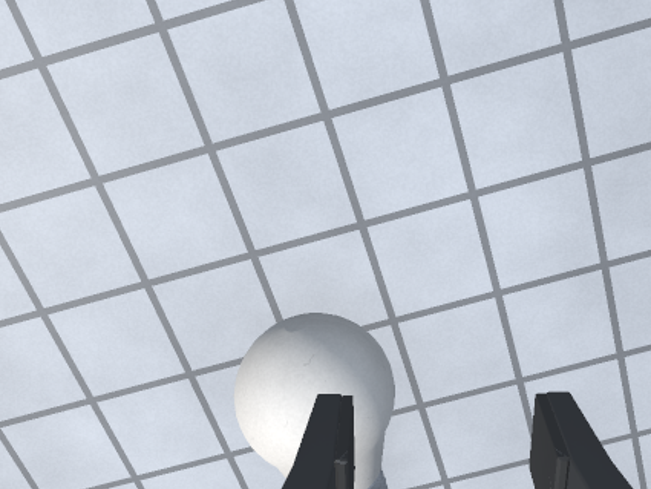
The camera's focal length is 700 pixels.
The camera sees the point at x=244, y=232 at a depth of 20.1 cm.
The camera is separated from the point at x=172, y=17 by 18 cm.
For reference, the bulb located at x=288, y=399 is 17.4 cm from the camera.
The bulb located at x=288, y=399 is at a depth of 17.4 cm.
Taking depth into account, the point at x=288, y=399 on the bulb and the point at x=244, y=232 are 5.1 cm apart.
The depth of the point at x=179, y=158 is 19.4 cm.
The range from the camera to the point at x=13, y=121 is 19.3 cm.
